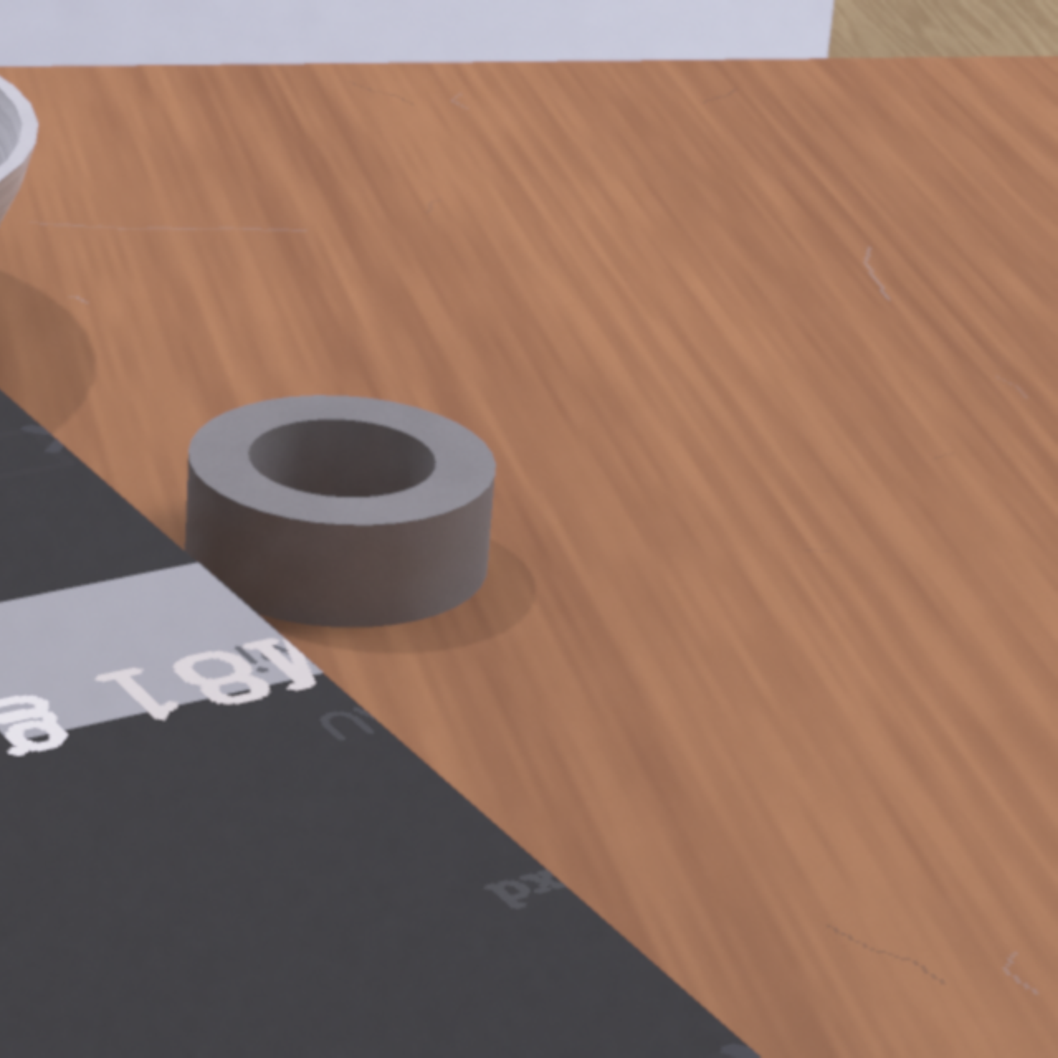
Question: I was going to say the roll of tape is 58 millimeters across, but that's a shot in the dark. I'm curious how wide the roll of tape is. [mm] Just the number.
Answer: 51

